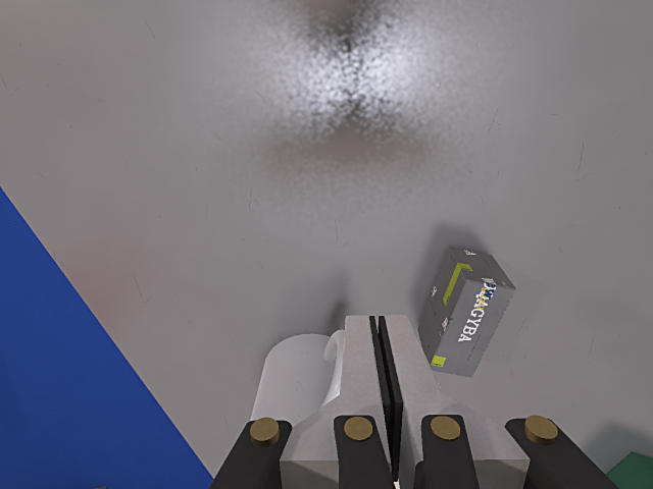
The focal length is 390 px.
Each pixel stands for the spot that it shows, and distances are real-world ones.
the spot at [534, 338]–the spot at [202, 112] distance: 0.279 meters
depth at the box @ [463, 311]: 0.229 meters
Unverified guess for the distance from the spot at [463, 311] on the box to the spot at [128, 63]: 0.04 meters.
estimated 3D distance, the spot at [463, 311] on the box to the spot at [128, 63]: 0.239 meters
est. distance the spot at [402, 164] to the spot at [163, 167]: 0.148 meters
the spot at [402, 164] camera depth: 0.235 meters
